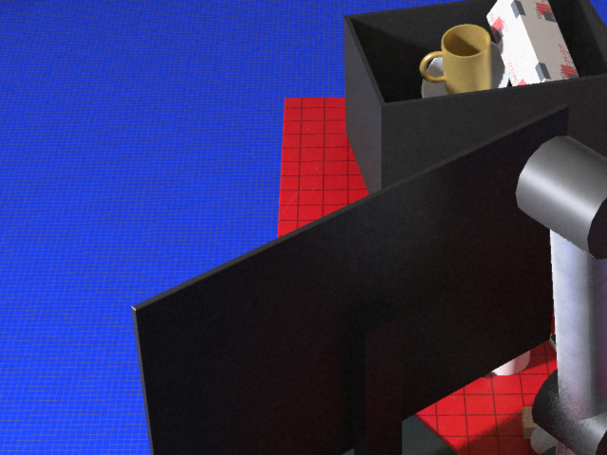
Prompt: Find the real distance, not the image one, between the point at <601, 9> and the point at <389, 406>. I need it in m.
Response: They're about 2.99 meters apart.

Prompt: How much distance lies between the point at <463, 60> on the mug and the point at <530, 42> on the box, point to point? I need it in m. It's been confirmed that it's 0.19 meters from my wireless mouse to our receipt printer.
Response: About 0.1 meters apart.

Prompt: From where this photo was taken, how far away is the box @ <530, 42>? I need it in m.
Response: It's 2.38 meters away.

